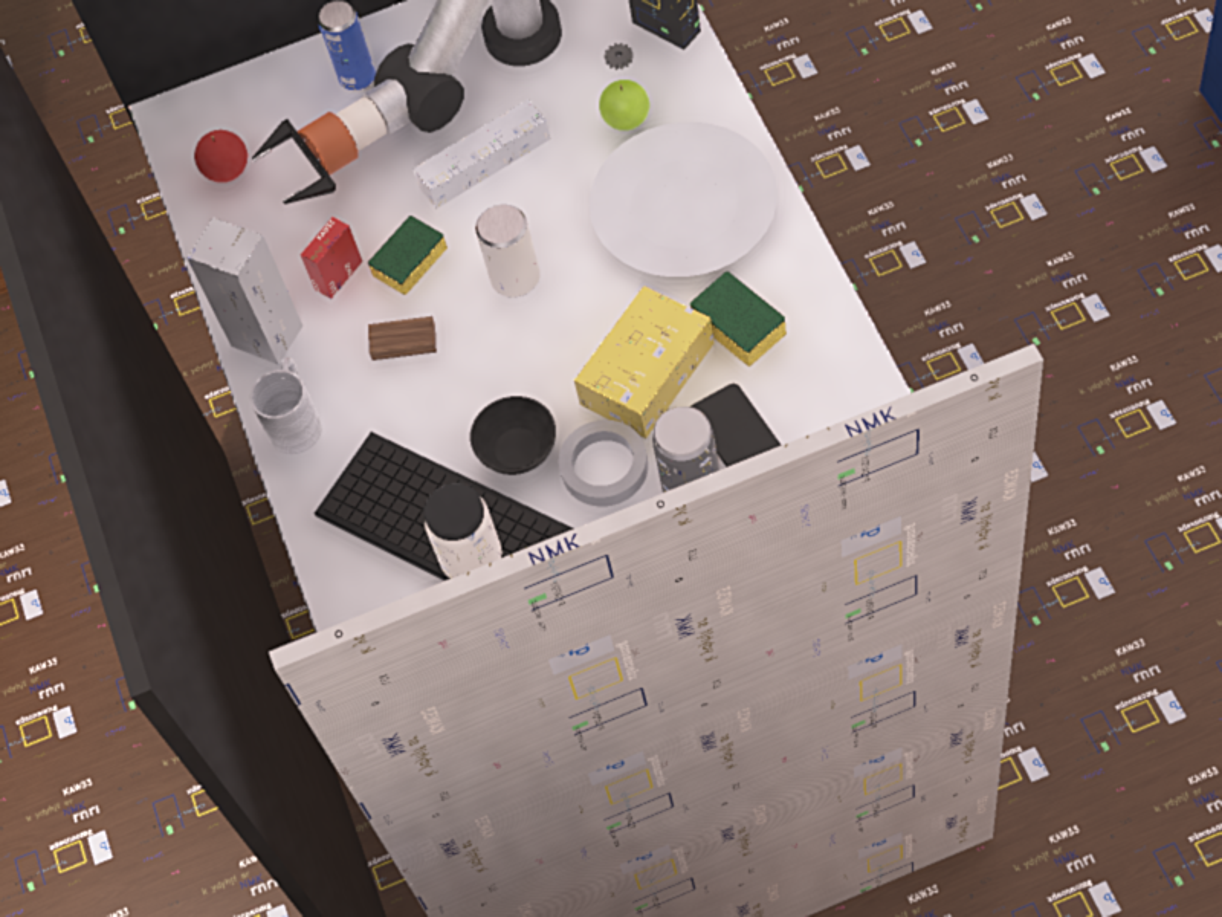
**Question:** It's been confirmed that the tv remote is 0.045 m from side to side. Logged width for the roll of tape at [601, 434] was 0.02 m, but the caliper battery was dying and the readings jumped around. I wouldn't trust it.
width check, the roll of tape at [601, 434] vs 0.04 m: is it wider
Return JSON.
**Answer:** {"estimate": true}

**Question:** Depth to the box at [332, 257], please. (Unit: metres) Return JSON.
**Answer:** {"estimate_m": 2.85}

